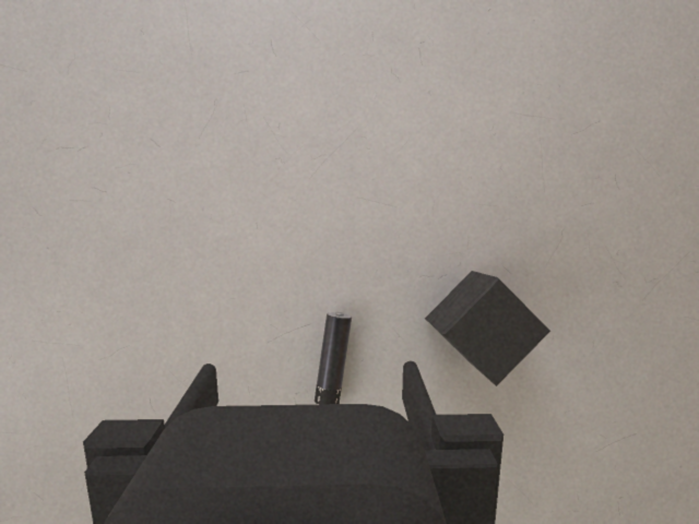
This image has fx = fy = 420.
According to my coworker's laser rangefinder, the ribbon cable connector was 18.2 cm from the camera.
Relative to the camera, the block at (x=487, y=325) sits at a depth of 20.6 cm.
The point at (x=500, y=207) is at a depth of 24.2 cm.
